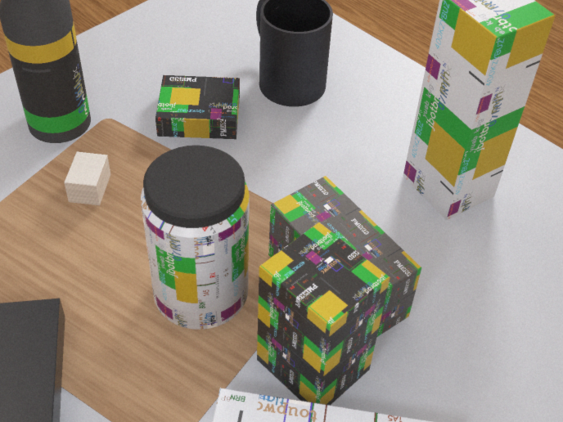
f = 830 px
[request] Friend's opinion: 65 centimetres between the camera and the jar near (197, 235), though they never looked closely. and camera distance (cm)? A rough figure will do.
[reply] About 63 centimetres
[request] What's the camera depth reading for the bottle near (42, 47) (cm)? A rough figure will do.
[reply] About 79 centimetres
